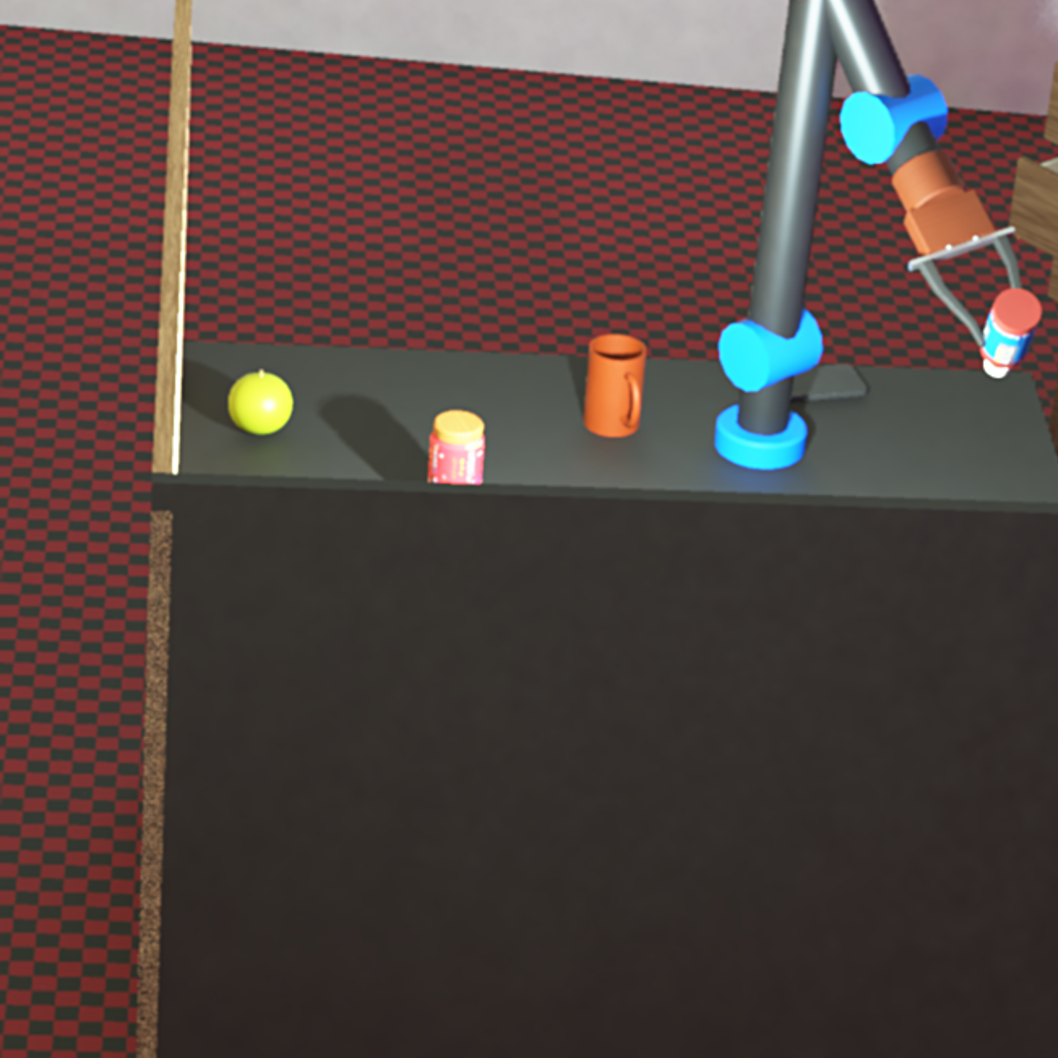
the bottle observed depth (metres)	4.82
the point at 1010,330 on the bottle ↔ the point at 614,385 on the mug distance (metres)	0.6
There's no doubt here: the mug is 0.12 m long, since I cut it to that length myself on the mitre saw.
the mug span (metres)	0.12
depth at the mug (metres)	5.06
